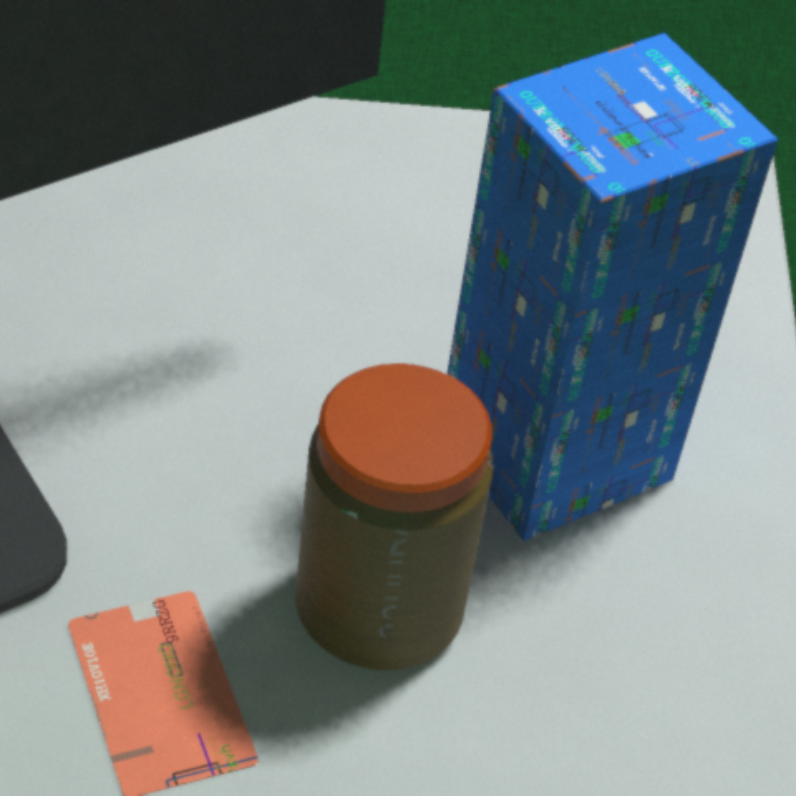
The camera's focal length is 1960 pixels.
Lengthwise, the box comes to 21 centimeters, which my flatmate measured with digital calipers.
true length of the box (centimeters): 21
